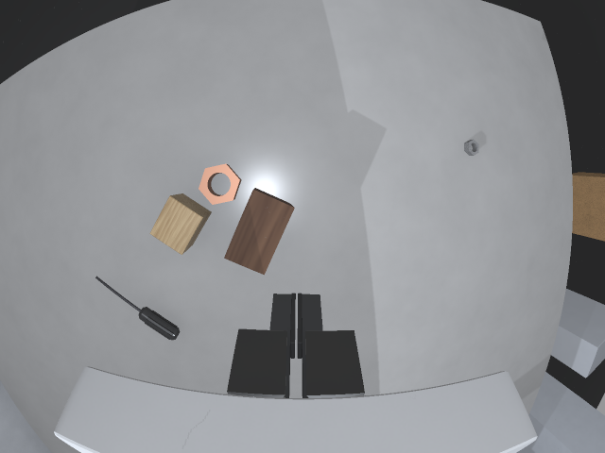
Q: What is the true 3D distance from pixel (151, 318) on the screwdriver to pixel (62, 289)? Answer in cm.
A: They're about 12.9 cm apart.
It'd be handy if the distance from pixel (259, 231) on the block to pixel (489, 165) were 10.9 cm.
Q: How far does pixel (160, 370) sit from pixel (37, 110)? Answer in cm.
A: Straight line: 33.7 cm.
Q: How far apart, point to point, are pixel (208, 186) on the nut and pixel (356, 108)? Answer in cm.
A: Roughly 15.6 cm in a straight line.
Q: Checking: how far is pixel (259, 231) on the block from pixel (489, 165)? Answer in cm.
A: It's about 27.4 cm.
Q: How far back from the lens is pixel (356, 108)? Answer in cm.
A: Looks like 25.2 cm.
